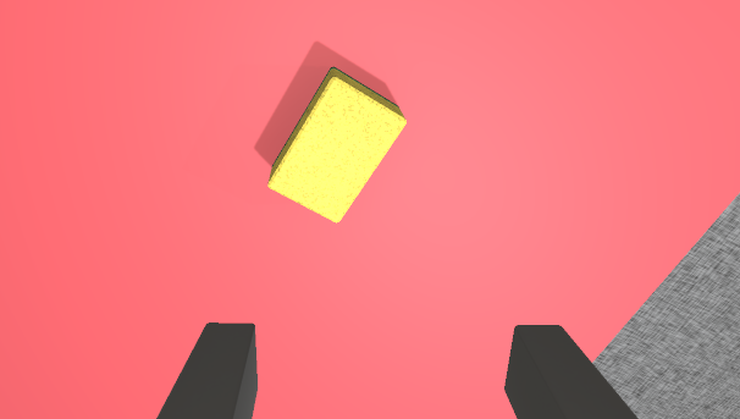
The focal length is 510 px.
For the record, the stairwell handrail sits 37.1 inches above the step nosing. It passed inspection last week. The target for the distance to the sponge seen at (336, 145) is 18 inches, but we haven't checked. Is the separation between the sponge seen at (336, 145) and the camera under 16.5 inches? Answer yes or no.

Yes

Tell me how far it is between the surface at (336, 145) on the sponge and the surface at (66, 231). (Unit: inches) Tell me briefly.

My estimate is 9.2 inches.

